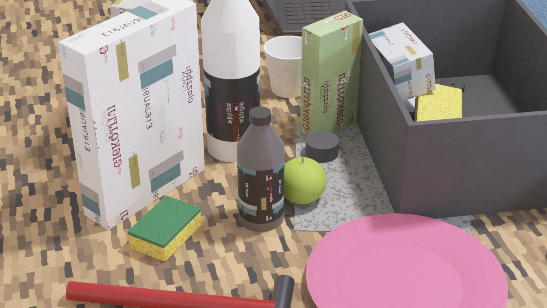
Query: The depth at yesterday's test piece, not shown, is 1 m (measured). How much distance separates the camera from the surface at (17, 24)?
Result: 1.84 m
